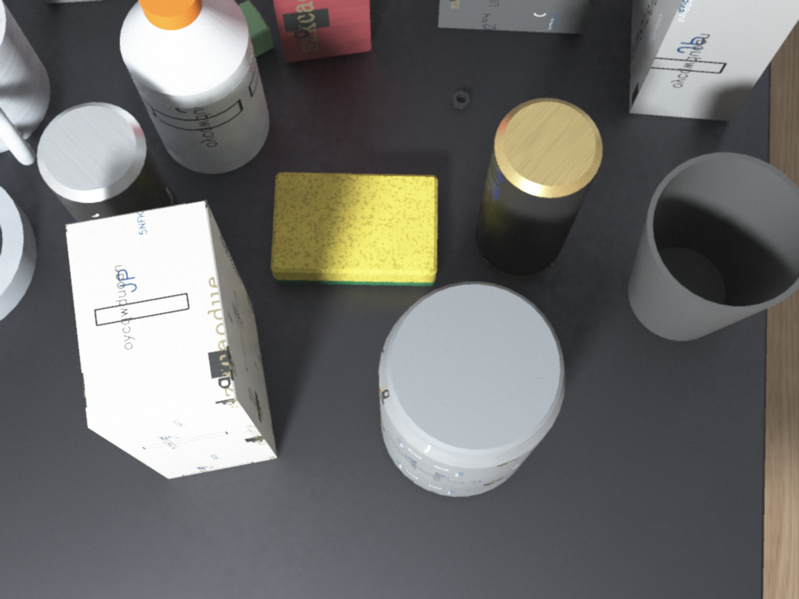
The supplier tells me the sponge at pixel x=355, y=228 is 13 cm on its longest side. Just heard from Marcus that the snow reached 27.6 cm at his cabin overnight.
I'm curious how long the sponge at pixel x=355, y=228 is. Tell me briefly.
According to the information above, 13 cm.
